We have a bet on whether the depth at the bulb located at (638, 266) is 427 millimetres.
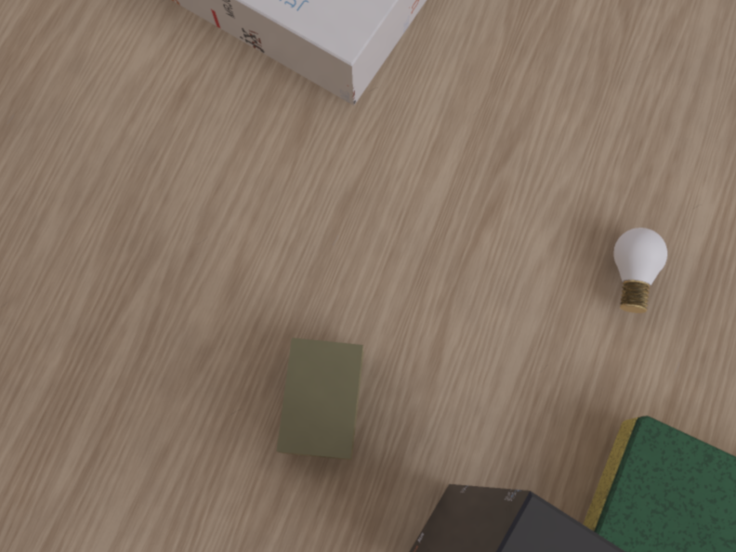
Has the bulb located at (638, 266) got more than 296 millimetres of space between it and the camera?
Yes.

